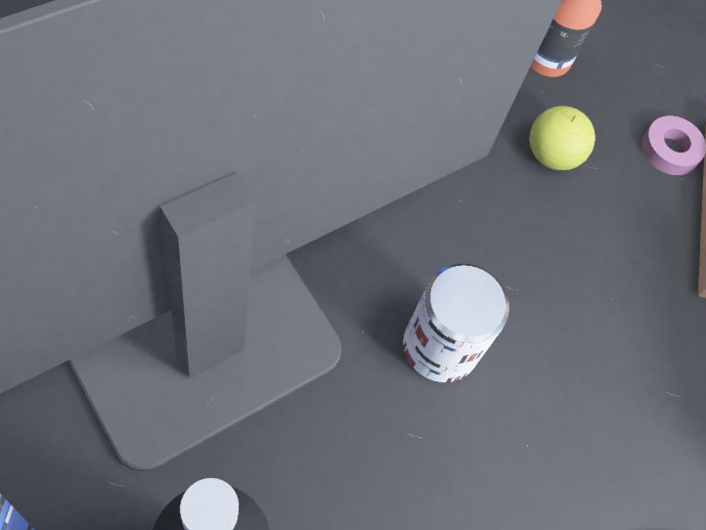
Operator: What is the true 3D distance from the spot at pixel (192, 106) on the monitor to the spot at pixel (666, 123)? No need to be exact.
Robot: approx. 67 centimetres
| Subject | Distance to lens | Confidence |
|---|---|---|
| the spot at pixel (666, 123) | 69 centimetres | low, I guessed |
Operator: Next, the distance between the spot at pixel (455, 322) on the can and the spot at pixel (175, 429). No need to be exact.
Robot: approx. 26 centimetres
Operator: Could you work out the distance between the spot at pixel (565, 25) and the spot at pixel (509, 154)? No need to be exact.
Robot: approx. 15 centimetres
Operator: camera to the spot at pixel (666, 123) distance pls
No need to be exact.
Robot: approx. 100 centimetres
